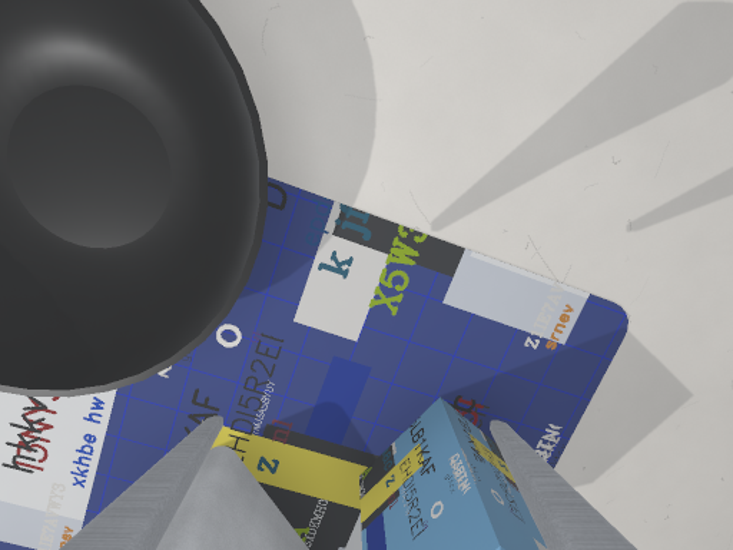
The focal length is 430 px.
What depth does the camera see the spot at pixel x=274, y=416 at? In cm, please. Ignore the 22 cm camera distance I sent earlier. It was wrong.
Depth: 22.8 cm.
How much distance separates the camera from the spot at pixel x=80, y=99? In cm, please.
It's about 18.3 cm away.
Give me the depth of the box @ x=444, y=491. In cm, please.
Looks like 17.7 cm.
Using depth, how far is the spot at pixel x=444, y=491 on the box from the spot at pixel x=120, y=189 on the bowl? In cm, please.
Looks like 19.1 cm.
